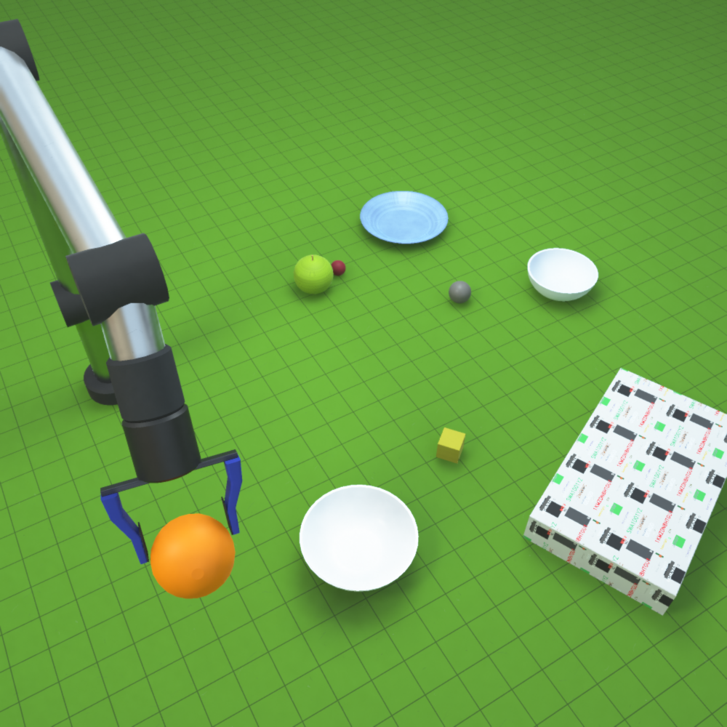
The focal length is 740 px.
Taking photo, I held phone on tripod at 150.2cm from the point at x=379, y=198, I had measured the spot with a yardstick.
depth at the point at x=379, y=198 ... 150.2cm.
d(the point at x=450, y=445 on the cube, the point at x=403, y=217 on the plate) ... 59.1cm.
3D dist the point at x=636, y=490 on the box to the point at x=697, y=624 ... 17.7cm.
